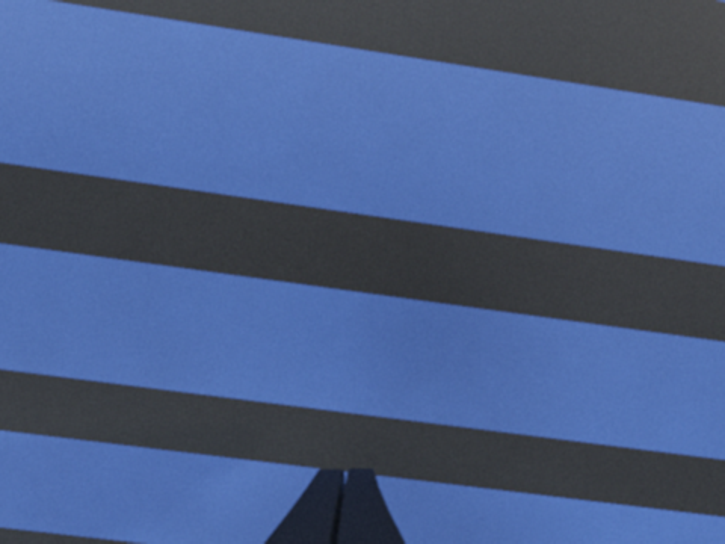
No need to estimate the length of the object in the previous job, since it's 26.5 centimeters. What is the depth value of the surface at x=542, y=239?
Approx. 13 centimeters.
